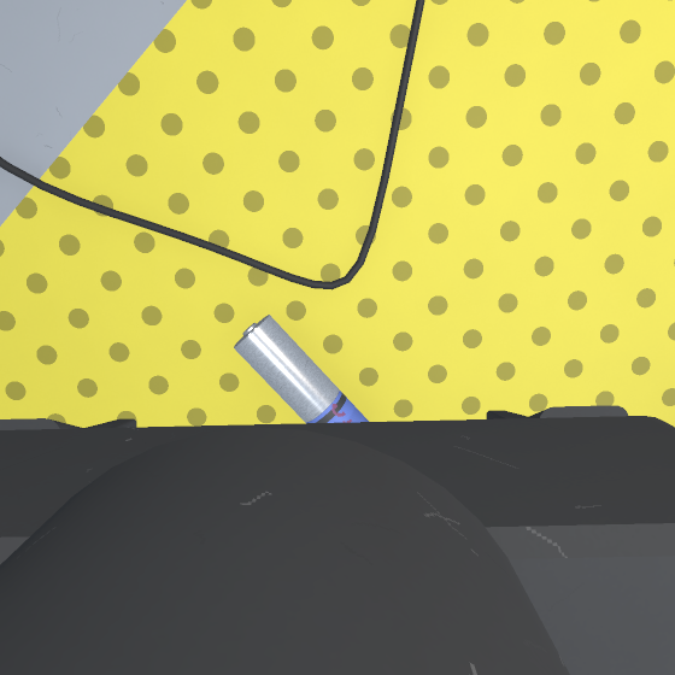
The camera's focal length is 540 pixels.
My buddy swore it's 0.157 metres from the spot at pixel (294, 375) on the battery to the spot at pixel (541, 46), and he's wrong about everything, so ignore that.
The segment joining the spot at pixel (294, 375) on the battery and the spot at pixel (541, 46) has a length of 0.149 metres.
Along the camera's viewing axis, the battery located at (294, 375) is 0.198 metres out.
